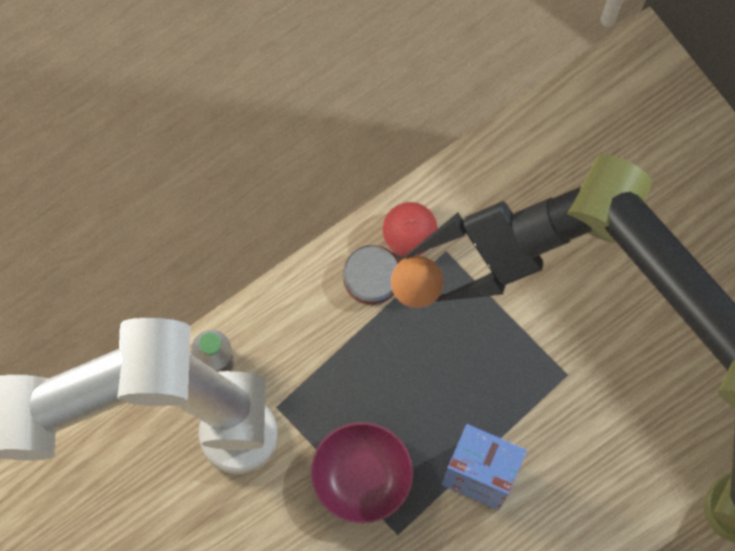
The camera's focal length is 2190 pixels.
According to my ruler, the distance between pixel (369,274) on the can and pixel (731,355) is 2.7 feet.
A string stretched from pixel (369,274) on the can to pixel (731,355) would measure 2.7 feet.
